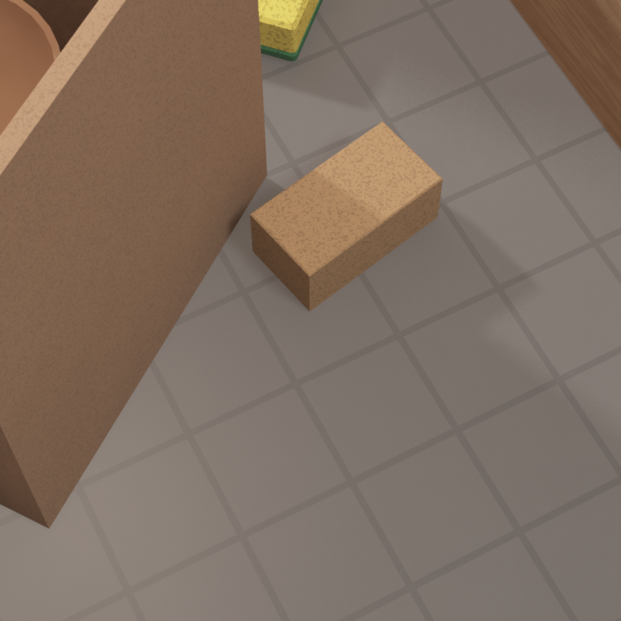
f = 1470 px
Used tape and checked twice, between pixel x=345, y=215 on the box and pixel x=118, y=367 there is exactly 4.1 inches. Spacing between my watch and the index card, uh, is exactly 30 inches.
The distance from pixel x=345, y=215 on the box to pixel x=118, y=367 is 4.1 inches.
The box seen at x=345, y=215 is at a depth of 21.8 inches.
